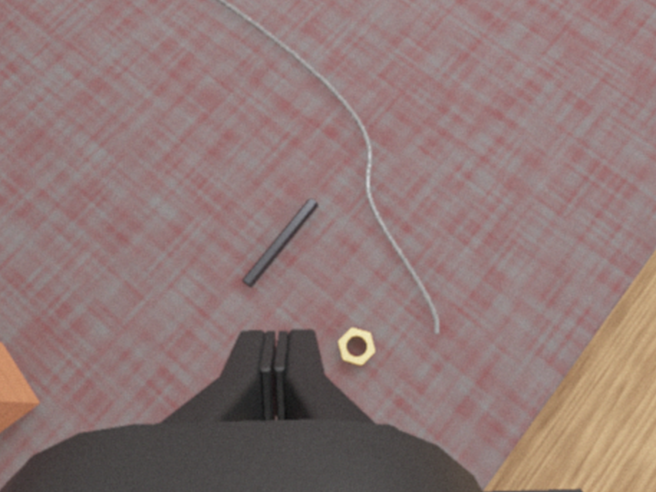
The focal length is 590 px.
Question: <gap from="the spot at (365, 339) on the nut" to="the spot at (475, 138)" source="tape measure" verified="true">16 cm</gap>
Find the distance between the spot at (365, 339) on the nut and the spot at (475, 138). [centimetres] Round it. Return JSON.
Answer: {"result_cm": 16}

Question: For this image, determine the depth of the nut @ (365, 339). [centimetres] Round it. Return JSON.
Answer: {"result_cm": 36}

